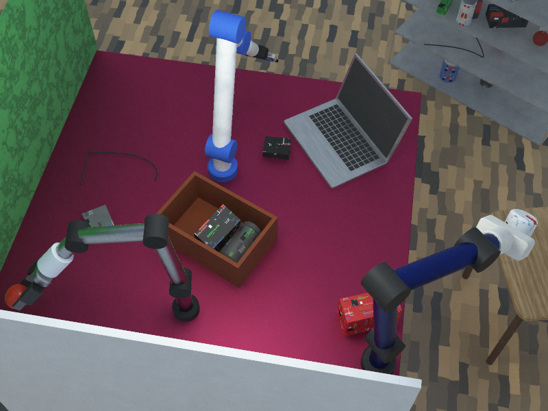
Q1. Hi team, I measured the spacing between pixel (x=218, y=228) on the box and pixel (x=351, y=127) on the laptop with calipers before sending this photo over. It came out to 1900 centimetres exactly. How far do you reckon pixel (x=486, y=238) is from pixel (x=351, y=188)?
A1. The distance is about 71 centimetres.

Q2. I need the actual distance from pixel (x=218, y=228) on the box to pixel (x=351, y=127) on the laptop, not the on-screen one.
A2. 1900 centimetres can't be right. It looks like about 64 centimetres.

